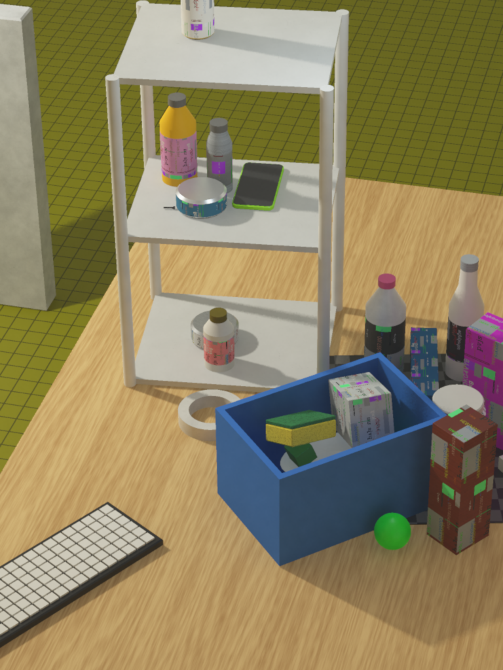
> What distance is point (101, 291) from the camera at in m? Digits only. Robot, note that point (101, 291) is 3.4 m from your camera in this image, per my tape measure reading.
3.4
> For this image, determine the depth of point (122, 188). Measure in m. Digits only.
2.2
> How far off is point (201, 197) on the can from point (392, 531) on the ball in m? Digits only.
0.5
